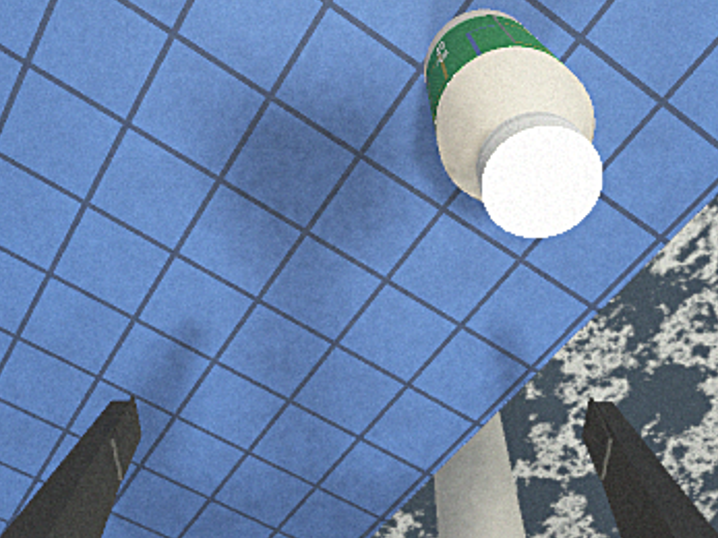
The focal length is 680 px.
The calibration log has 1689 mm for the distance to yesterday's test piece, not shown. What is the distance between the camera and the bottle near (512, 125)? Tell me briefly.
Roughly 169 mm from the viewpoint.
